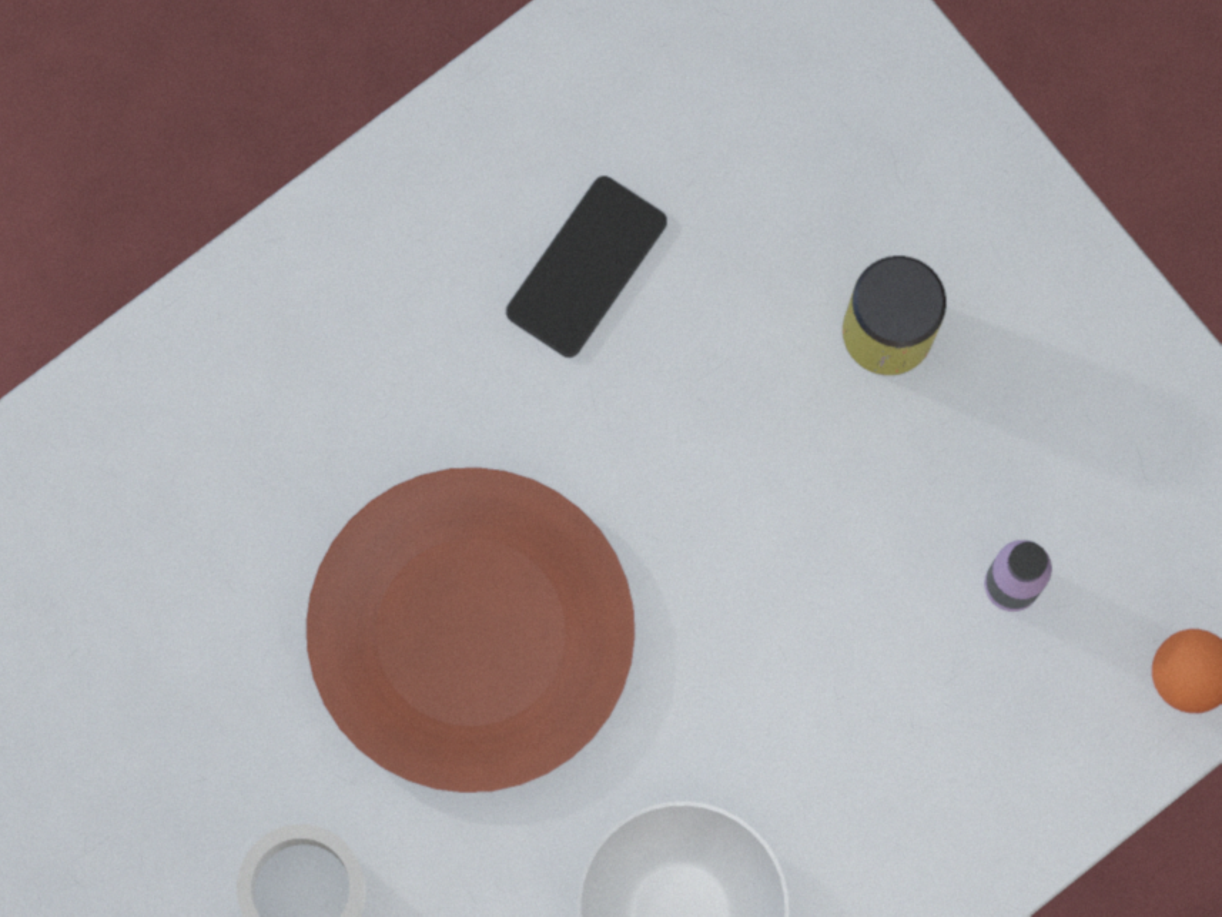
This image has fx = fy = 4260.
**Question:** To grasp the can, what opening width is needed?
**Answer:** 0.07 m.

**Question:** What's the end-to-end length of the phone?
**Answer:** 0.14 m.

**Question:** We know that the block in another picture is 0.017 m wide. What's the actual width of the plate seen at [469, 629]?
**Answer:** 0.26 m.

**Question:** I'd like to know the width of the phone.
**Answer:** 0.07 m.

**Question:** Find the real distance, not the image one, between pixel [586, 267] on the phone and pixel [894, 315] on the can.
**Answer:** 0.27 m.

